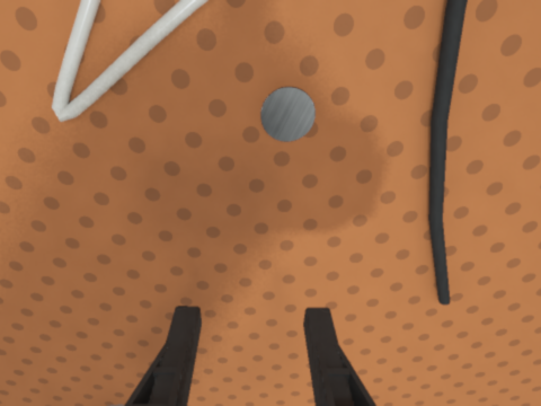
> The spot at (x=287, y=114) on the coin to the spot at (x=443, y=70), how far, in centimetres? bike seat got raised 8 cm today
6.3 cm
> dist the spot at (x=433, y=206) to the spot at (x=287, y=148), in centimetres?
8 cm
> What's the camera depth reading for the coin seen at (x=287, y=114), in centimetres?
13.6 cm
